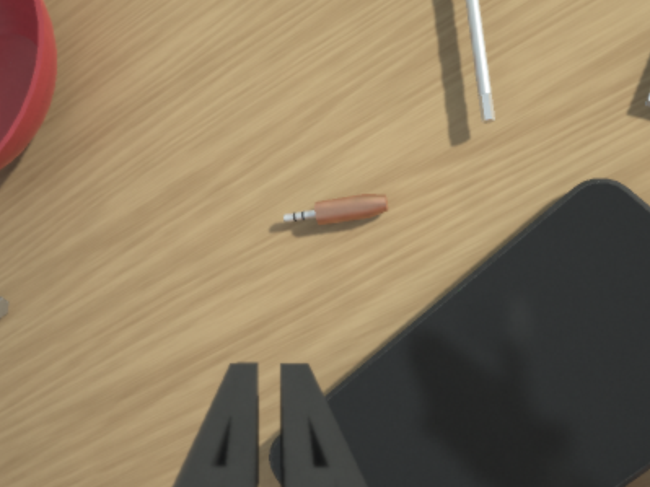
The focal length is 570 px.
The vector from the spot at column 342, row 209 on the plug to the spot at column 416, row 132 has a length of 4.1 cm.
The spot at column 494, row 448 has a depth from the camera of 19.5 cm.
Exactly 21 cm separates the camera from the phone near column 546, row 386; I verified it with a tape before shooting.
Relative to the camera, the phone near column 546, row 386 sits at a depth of 21 cm.
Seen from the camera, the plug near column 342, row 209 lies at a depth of 23.5 cm.
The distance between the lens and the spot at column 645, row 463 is 20 cm.
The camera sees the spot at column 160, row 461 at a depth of 25.2 cm.
